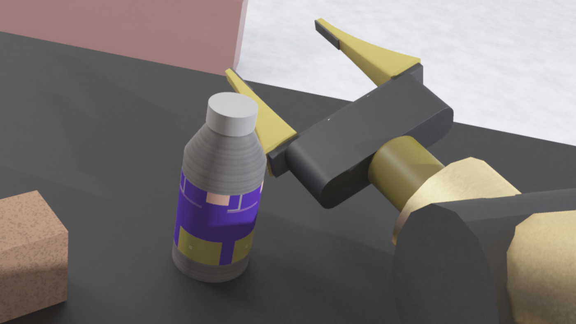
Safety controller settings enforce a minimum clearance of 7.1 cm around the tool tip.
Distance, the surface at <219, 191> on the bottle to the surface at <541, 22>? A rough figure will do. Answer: 278 cm
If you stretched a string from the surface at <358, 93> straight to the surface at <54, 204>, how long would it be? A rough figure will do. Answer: 173 cm
